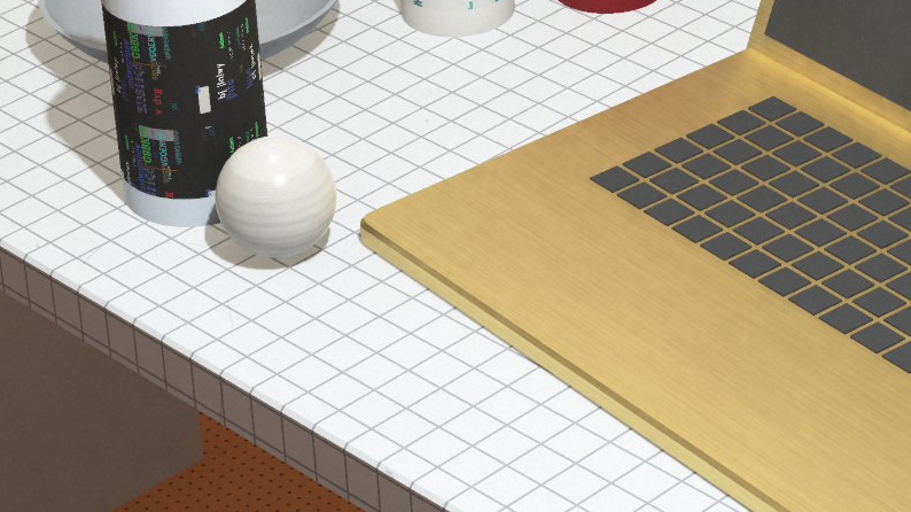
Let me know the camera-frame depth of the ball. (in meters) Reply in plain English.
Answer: Around 1.47 m.
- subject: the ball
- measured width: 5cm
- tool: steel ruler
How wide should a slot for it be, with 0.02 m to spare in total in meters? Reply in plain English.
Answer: That would be 0.07 m.
